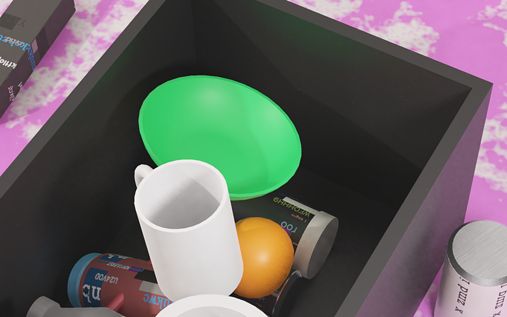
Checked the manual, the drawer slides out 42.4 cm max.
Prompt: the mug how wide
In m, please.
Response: Around 0.07 m.

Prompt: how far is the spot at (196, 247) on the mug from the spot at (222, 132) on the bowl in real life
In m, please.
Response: Around 0.195 m.

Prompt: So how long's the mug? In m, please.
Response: Around 0.107 m.

